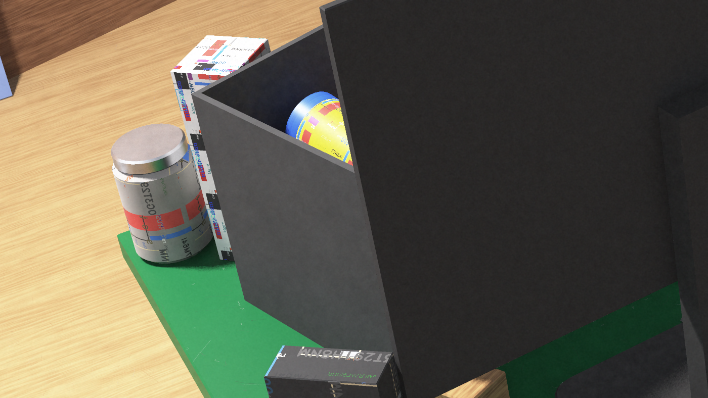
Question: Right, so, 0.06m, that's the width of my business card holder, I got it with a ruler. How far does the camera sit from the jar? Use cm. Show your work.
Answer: Actual span ≈ 7.6 cm
Endpoints: (121, 204), (199, 183)
Span in pixels = √((199 − 121)² + (204 − 183)²) = 81 px
Focal length ≈ 1920 px
Depth = focal length × actual span ÷ span in pixels = 1920 × 7.6 ÷ 81 = 180.1 cm
